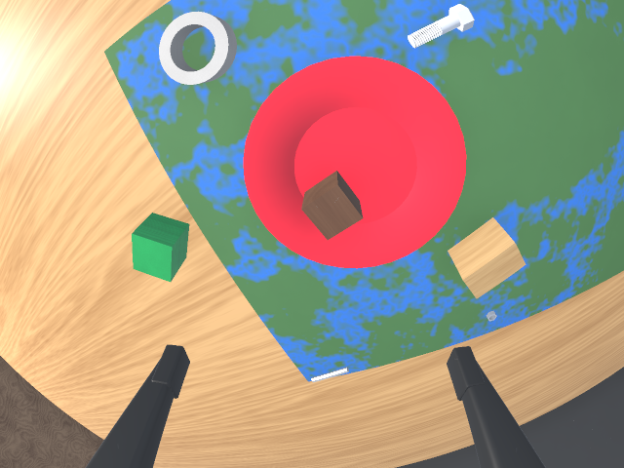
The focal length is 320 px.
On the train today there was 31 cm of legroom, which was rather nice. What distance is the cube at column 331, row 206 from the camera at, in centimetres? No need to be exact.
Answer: 20
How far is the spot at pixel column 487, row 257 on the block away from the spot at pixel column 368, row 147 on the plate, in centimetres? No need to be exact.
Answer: 12
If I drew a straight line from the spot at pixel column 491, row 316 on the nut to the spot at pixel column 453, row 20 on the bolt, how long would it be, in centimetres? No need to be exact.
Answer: 28
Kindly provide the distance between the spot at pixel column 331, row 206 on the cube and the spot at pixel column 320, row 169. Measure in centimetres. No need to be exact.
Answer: 3
